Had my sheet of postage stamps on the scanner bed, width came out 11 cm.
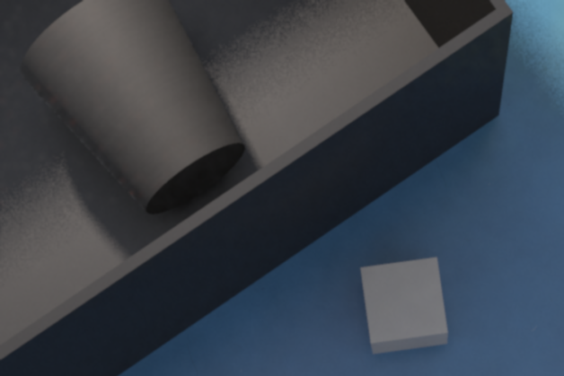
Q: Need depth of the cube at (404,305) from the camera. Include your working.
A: Physical span ≈ 3.7 cm
Endpoints: (367, 310), (441, 300)
Span in pixels = √((441 − 367)² + (310 − 300)²) = 75 px
Focal length ≈ 1900 px
Depth = focal length × physical span ÷ span in pixels = 1900 × 3.7 ÷ 75 = 93.7 cm
